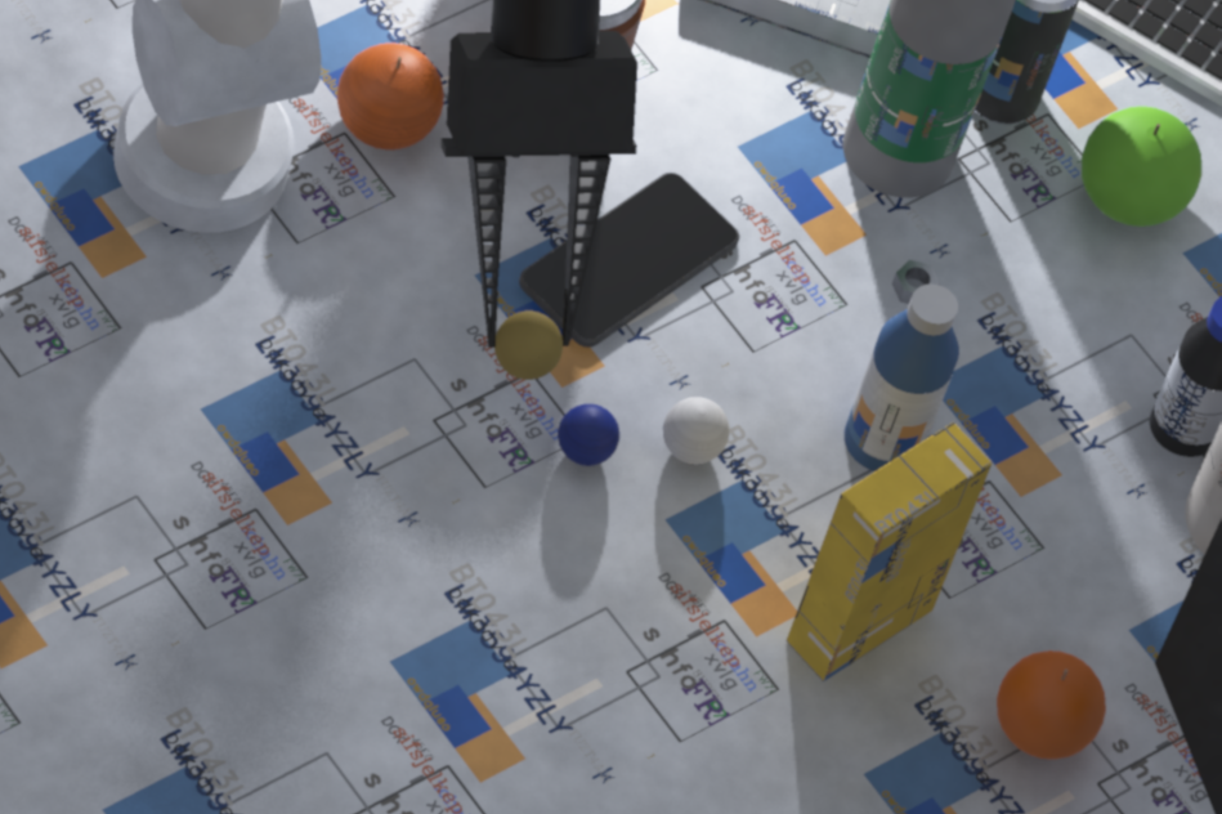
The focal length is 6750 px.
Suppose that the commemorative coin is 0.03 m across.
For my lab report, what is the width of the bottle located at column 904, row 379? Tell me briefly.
Probably around 0.05 m.
